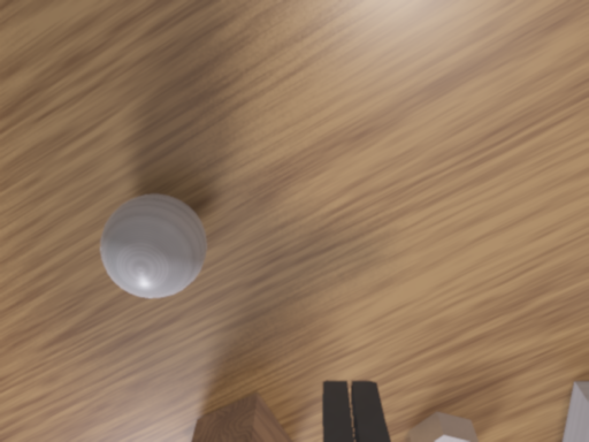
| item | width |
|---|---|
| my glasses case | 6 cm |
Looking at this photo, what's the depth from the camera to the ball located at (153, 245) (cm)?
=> 21.8 cm
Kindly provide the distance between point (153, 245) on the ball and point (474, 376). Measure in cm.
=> 17.2 cm
